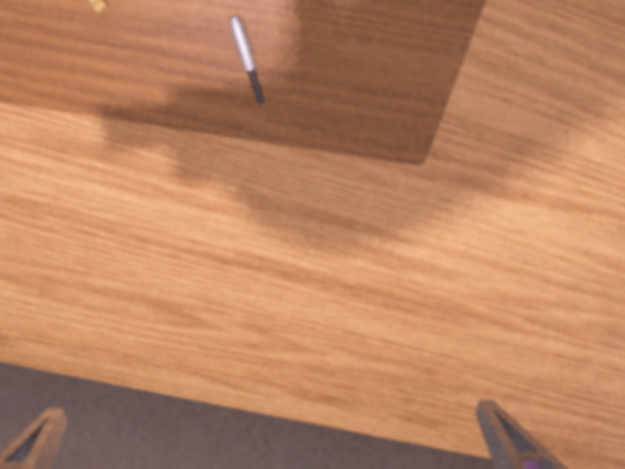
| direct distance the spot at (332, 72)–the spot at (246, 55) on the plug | 2.8 inches |
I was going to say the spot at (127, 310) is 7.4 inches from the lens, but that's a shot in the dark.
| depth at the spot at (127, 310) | 20.4 inches |
